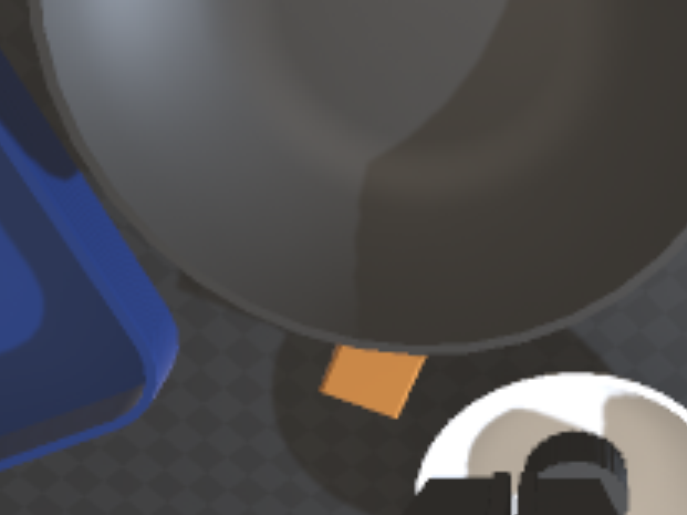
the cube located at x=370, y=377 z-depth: 324 millimeters
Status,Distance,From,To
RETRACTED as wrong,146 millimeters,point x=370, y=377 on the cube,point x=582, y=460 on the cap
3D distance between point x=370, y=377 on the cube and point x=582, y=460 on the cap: 70 millimeters
